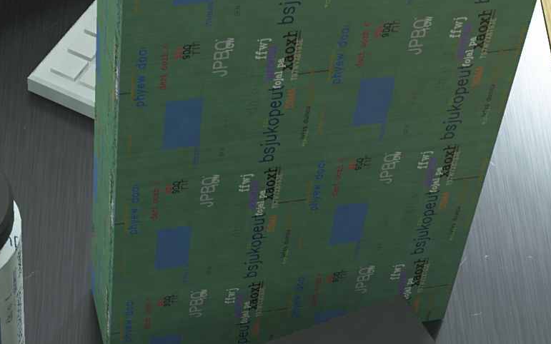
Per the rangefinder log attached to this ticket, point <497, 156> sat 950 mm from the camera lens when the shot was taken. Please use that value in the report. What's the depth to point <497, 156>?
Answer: 950 mm
